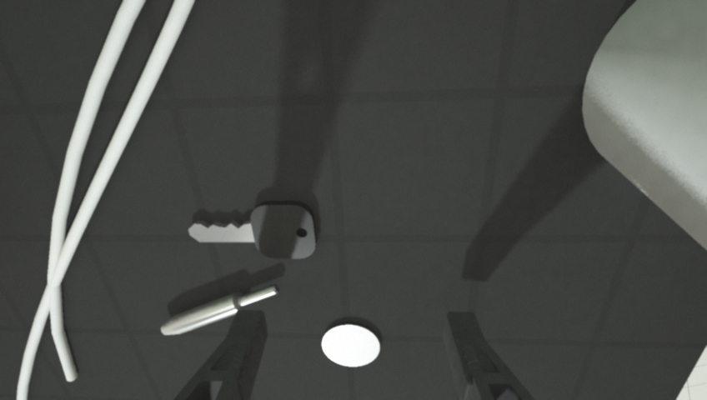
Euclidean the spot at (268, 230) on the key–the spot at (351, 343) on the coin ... 6.4 cm
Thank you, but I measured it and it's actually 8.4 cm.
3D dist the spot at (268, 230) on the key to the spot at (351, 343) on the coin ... 8.4 cm
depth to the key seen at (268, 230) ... 16.6 cm
